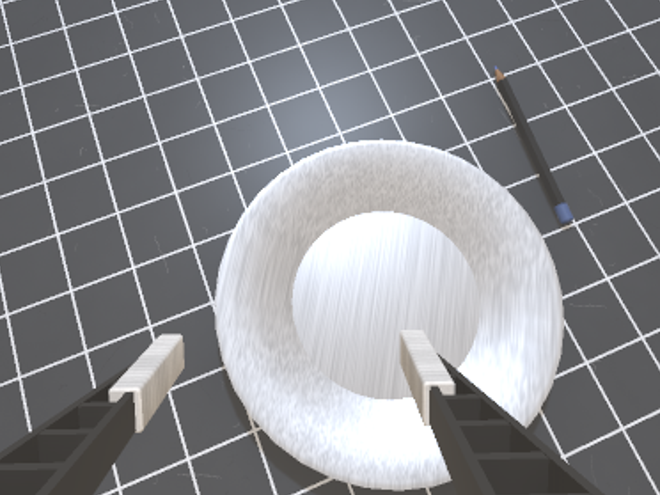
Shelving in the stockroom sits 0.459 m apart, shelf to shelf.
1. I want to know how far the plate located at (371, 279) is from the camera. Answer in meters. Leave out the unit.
0.291
